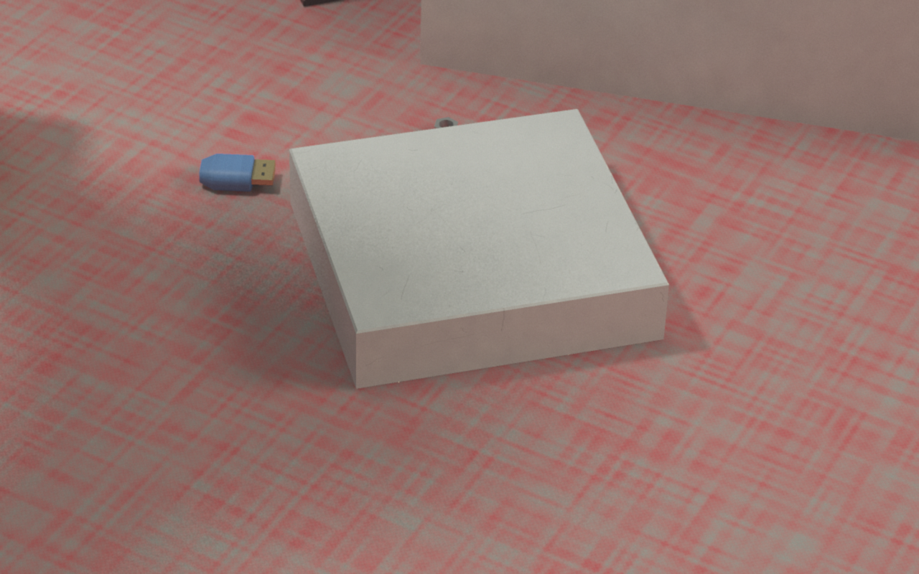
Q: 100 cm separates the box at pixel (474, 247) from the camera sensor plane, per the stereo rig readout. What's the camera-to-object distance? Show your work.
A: Distance from the camera ≈ 100.0 cm (your figure)
No estimate is needed, so the answer is 100.0 cm.
